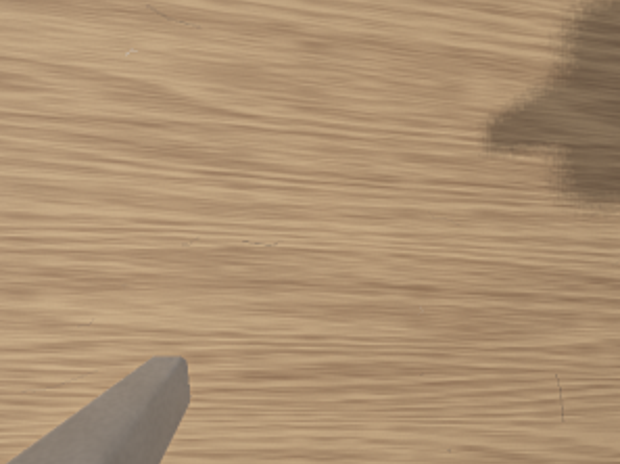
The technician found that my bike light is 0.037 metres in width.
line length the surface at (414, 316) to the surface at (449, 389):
0.032 metres.
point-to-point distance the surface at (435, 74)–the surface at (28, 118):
0.117 metres.
